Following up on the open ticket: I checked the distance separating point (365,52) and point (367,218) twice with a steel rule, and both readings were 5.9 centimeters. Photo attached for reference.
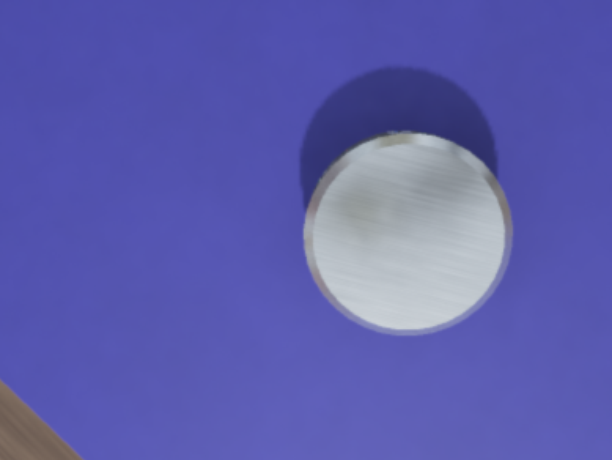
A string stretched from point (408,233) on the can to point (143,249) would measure 9.8 centimeters.
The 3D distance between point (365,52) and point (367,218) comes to 5.9 centimeters.
